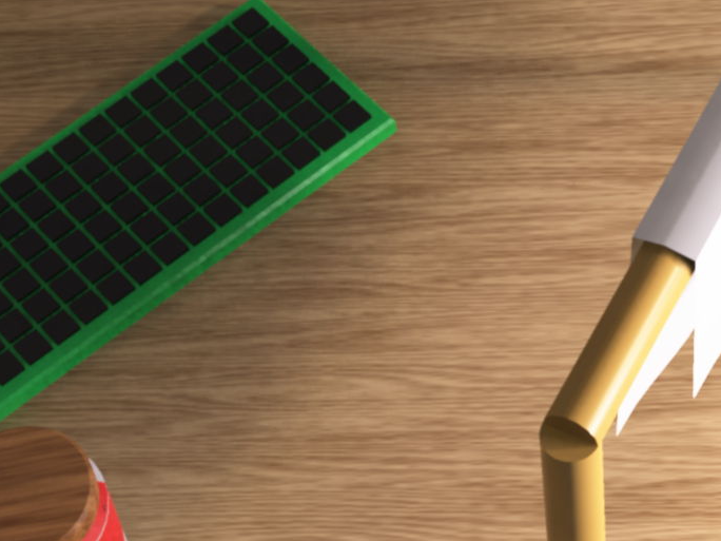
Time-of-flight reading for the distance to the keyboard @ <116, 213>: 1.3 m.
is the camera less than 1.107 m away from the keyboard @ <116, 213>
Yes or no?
No.
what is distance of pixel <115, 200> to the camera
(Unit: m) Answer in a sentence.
That's 1.307 m.
